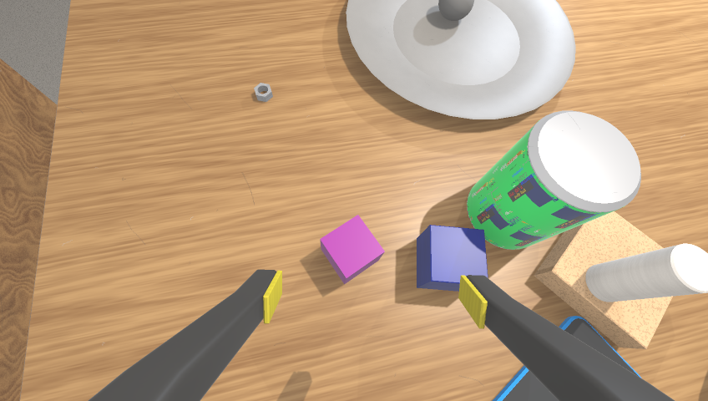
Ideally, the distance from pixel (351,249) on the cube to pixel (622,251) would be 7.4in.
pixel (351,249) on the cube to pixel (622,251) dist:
9.1in
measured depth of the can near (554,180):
7.8in
